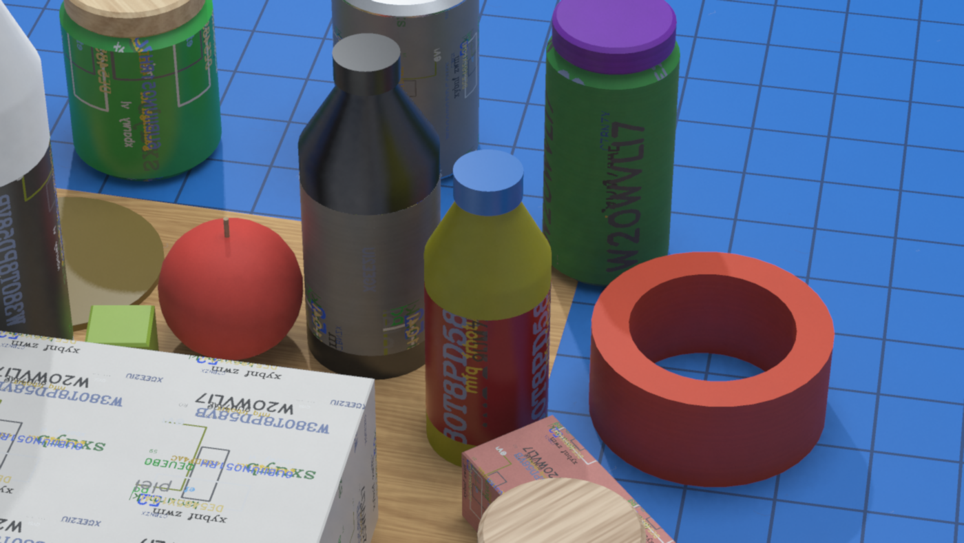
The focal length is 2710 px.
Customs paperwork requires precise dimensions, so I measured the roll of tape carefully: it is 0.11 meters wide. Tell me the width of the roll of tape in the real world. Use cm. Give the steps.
Actual span ≈ 11.0 cm (from the question)
There's nothing to calculate: the width is 11.0 cm.
